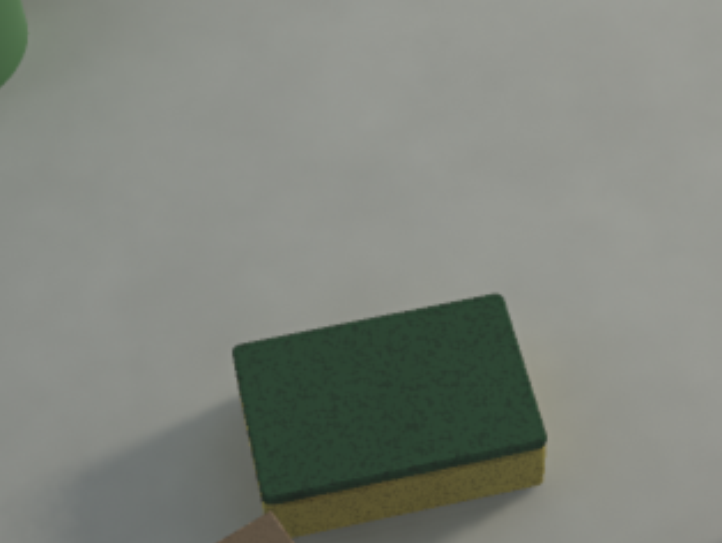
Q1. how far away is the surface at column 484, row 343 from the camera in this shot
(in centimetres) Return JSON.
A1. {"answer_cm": 68.7}

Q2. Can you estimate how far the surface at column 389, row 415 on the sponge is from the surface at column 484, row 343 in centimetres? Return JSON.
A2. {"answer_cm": 4.6}

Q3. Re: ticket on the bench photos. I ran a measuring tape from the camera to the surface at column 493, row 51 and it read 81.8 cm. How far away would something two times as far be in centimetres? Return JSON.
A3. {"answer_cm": 163.6}

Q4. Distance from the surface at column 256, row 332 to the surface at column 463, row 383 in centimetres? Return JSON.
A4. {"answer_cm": 9.9}

